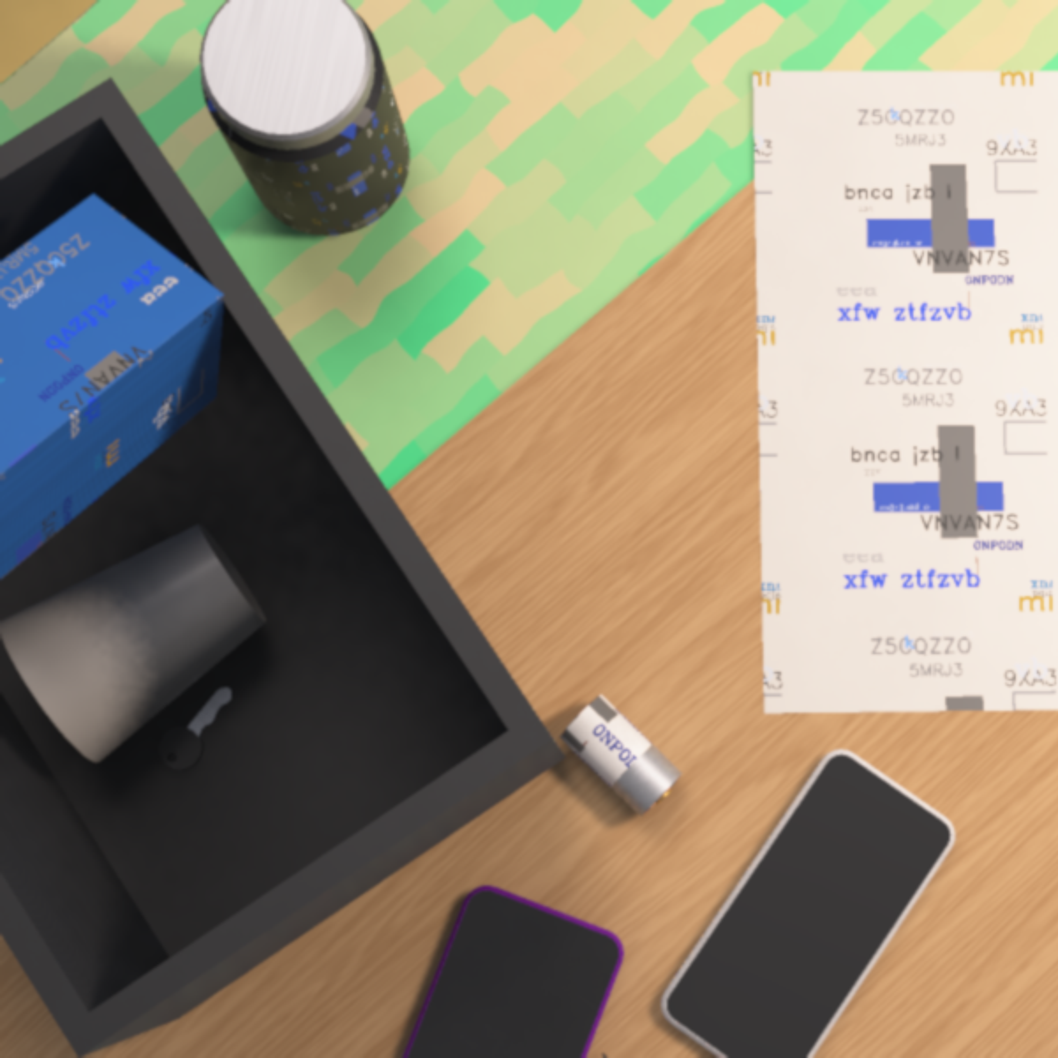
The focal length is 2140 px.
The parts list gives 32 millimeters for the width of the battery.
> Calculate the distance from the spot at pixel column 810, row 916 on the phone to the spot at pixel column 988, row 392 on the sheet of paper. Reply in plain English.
Straight line: 319 millimeters.
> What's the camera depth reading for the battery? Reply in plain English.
The depth is 1179 millimeters.
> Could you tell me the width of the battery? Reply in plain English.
No need to estimate: it's 32 millimeters.
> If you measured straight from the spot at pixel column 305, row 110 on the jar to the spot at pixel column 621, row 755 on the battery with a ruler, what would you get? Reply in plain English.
It comes to 383 millimeters.
